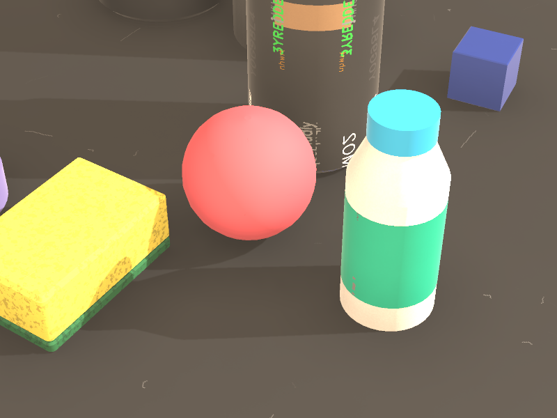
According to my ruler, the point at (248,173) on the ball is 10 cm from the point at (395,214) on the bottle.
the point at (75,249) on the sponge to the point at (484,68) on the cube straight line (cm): 32.8
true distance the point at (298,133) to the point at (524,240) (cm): 15.8
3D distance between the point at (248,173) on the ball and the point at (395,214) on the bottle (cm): 10
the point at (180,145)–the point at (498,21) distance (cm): 30.1
